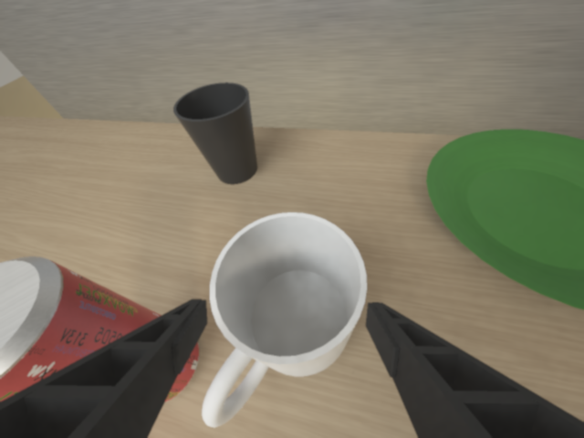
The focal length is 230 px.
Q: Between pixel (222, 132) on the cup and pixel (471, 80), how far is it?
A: The distance from pixel (222, 132) on the cup to pixel (471, 80) is 19.6 inches.
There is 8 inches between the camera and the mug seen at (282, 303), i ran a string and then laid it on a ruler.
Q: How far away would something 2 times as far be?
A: That would be 16 inches.
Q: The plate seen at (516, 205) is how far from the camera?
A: The depth of the plate seen at (516, 205) is 9.4 inches.
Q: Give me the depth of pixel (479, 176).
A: The camera is separated from pixel (479, 176) by 10.5 inches.
